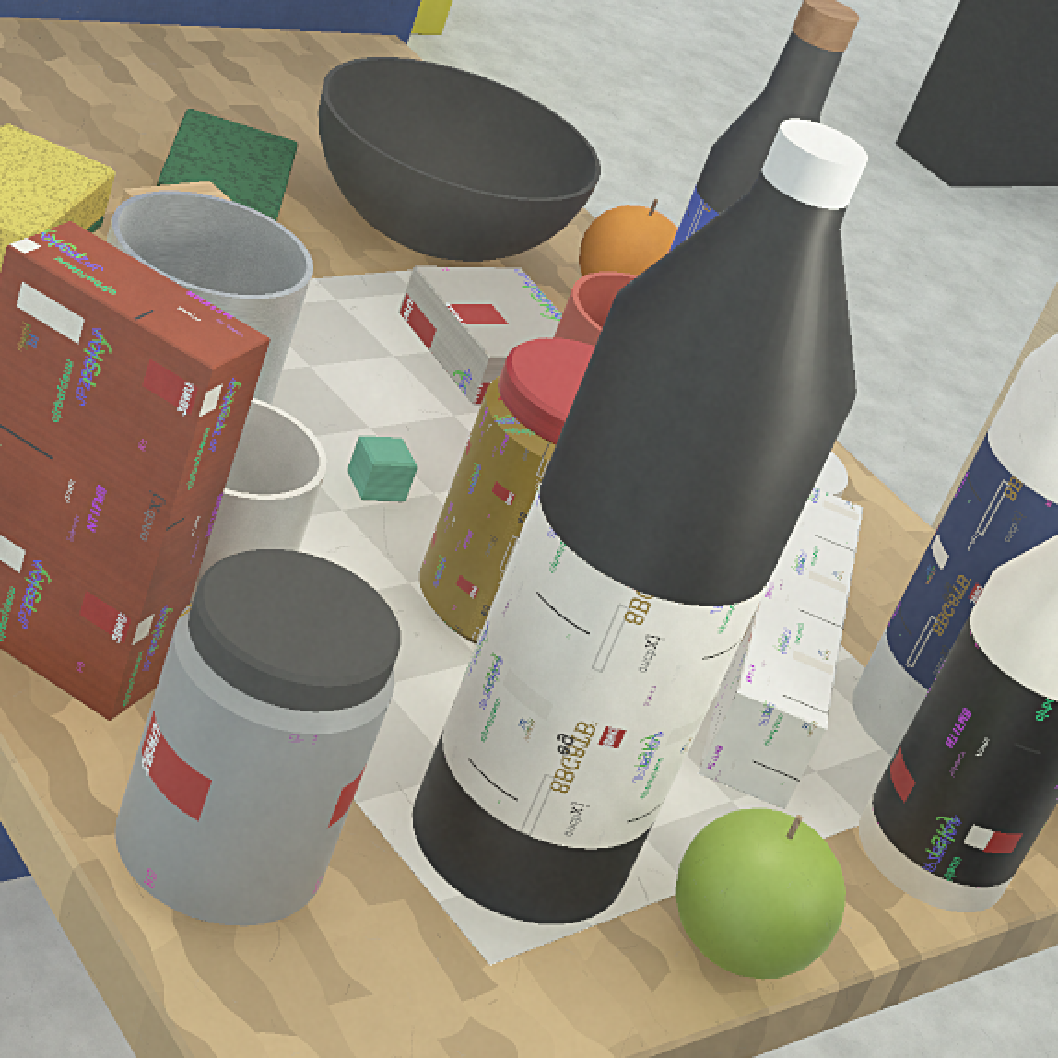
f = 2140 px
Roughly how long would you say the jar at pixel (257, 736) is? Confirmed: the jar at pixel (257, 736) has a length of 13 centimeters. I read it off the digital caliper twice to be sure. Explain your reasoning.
Physical span: about 13.0 cm (from the question)
There's nothing to calculate: the length is 13.0 cm.
